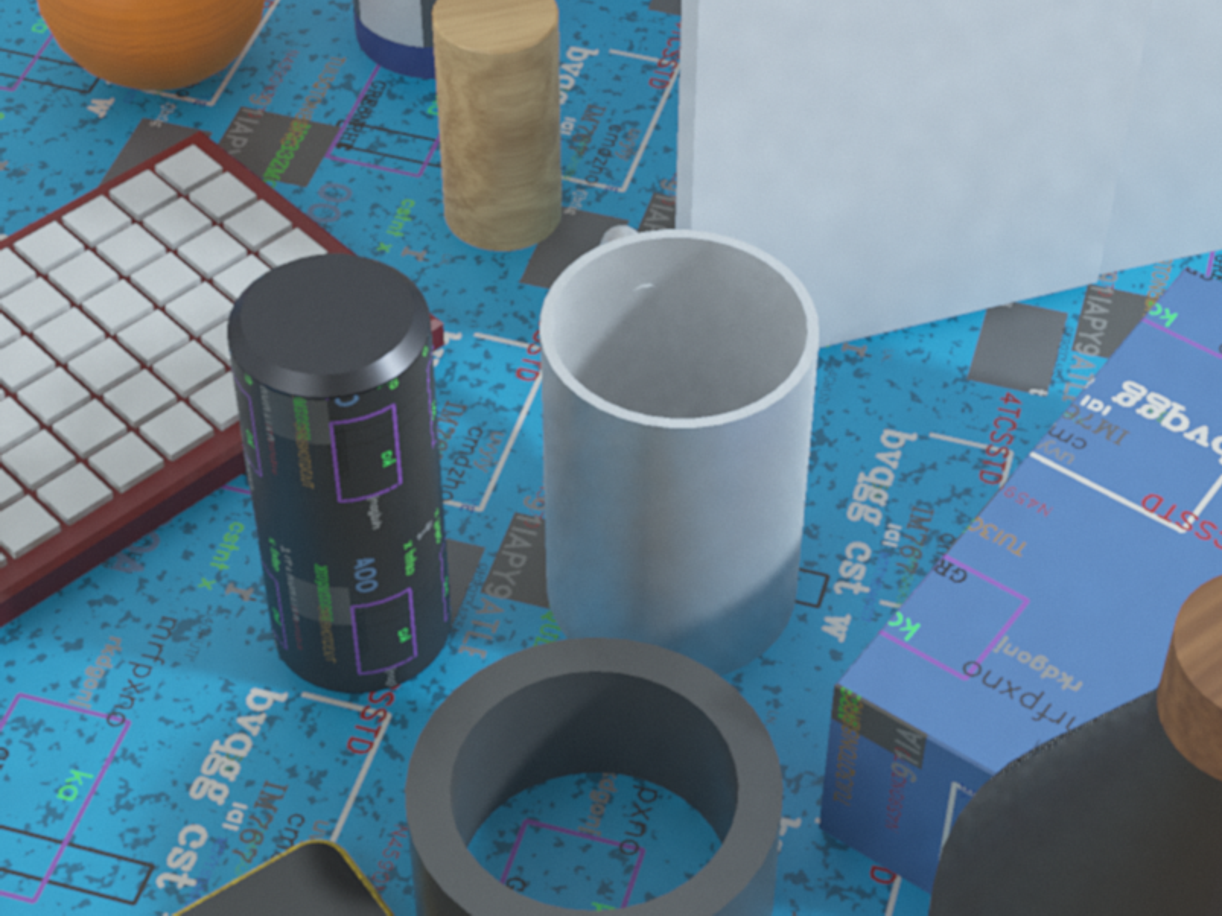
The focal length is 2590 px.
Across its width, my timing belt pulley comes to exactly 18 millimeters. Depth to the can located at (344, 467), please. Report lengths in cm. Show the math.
Actual size ≈ 5.2 cm
Edges: (249, 483), (439, 464)
Size in the image = sqrt((439 - 249)^2 + (483 - 464)^2) = 191 px
Distance from the camera = focal length * actual size / size in the image = 2590 * 5.2 / 191 = 70.5 cm
